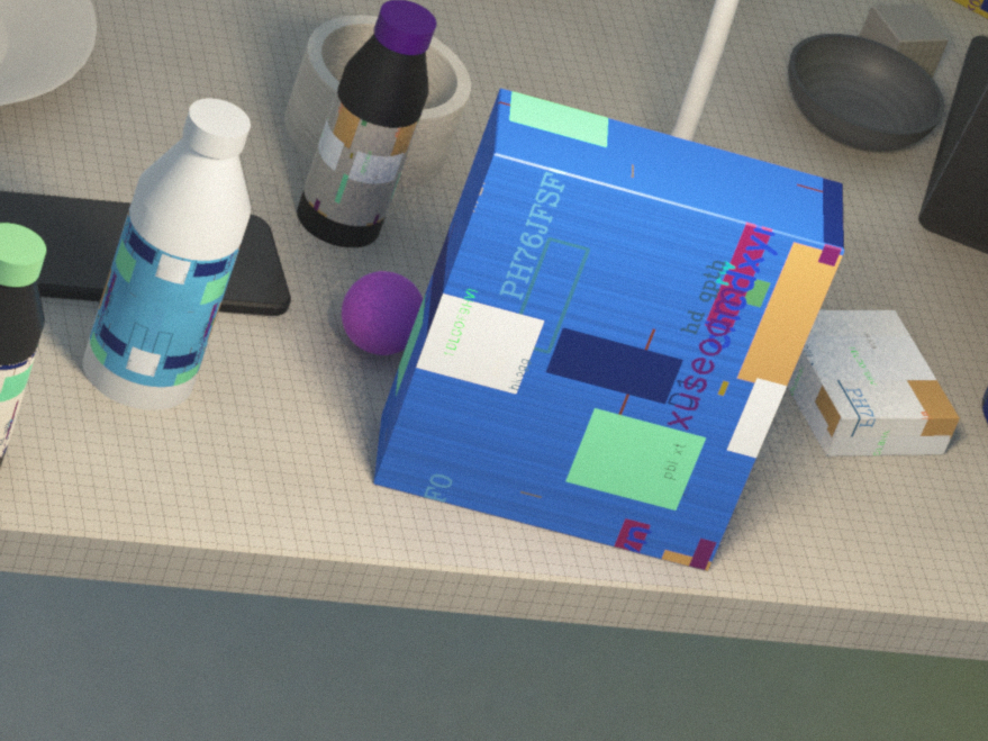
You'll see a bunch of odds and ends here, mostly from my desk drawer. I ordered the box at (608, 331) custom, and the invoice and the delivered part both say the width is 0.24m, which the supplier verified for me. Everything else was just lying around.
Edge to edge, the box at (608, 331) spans 0.24m.
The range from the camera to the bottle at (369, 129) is 3.16m.
